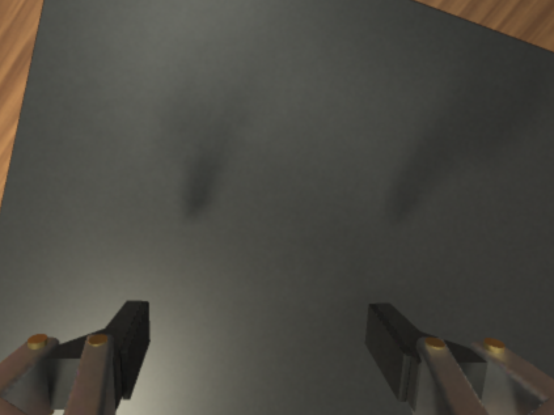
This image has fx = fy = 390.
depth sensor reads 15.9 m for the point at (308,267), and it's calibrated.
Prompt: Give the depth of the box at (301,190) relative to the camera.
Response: 15.1 cm

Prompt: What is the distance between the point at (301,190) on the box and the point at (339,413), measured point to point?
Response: 10.1 cm

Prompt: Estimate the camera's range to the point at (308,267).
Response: I think there's been a mix-up: it looks like 15.9 cm, not 15.9 m.

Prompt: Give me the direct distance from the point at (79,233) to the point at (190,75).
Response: 7.5 cm

